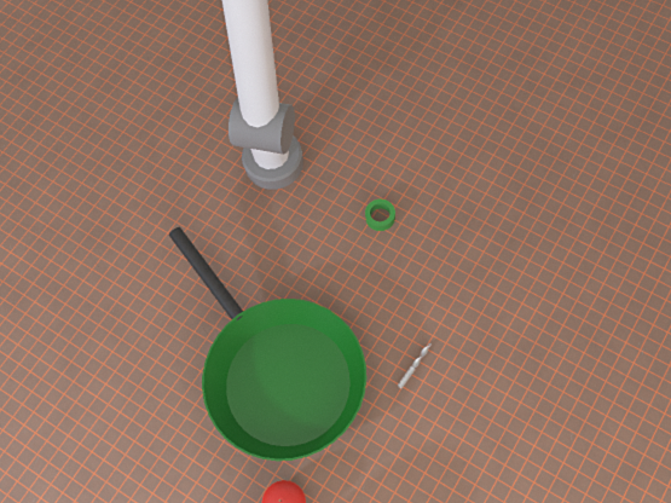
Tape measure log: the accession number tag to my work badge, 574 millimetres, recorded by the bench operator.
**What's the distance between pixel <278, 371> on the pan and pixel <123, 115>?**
Somewhere around 544 millimetres.

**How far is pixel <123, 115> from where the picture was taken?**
Approximately 1385 millimetres.

